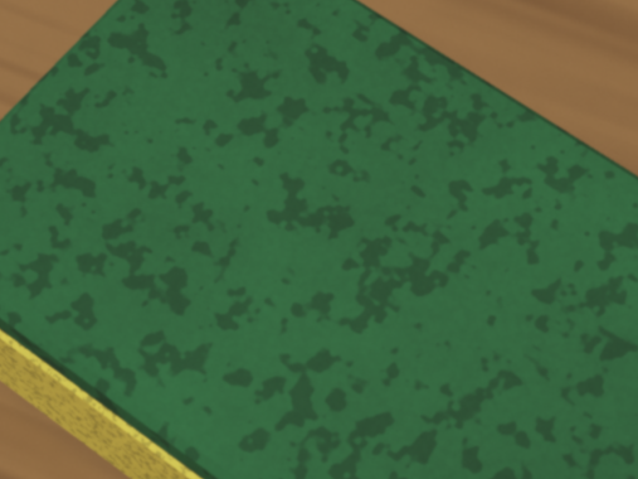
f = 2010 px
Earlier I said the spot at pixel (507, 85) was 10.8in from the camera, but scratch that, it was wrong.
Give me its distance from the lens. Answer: 10.1in
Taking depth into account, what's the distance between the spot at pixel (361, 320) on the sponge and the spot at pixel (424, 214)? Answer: 0.6in
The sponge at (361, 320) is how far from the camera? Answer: 8.4in
